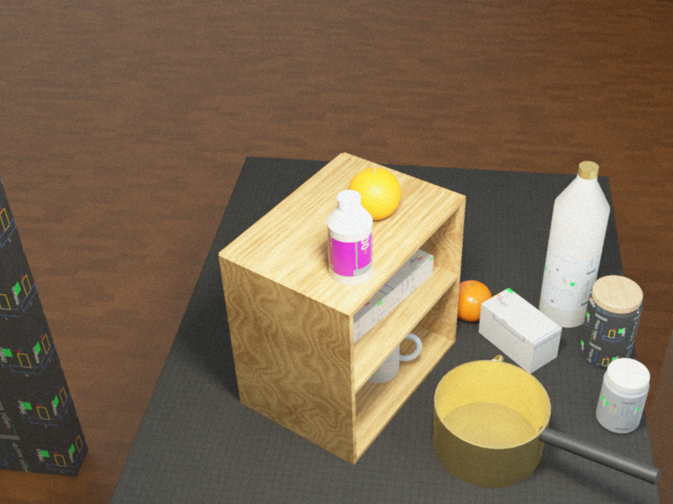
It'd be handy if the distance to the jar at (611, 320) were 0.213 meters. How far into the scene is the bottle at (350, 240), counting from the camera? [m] 1.166 meters
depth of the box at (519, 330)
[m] 1.479 meters
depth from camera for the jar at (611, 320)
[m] 1.43 meters
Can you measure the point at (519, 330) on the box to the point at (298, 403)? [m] 0.389 meters
